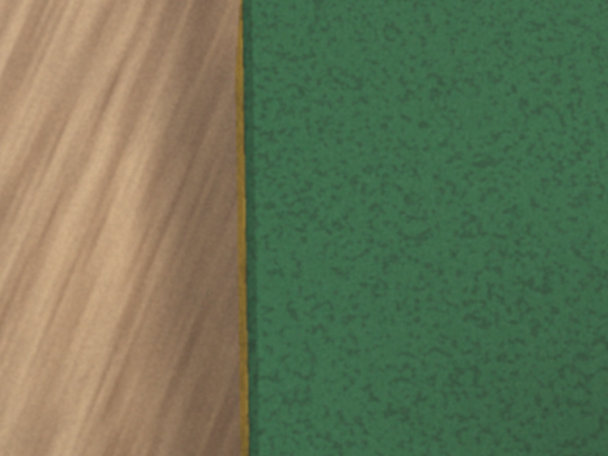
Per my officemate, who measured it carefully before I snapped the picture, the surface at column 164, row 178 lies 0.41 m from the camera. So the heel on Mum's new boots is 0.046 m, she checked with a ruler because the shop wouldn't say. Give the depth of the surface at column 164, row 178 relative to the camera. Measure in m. Seen from the camera, the surface at column 164, row 178 lies at a depth of 0.41 m.
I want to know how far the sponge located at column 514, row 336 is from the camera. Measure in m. Measured from the camera, the sponge located at column 514, row 336 is 0.376 m away.
